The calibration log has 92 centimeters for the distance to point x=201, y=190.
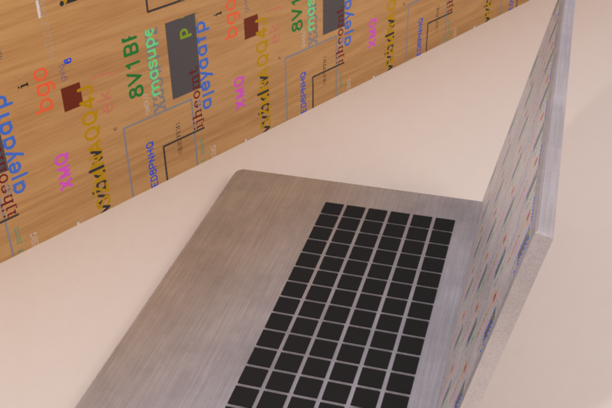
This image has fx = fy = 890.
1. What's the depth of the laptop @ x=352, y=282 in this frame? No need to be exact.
roughly 76 centimeters
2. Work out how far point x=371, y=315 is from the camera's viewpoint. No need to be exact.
roughly 73 centimeters
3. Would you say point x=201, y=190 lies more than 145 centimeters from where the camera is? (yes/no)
no
